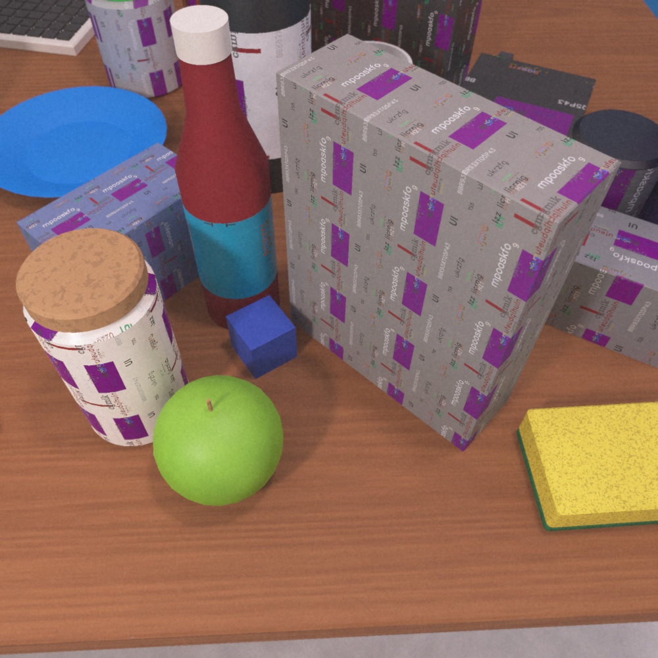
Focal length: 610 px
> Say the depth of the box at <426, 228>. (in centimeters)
~31.1 cm
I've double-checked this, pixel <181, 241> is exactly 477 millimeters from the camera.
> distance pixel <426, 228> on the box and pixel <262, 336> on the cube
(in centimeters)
~16.7 cm
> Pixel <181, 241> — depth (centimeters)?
47.7 cm
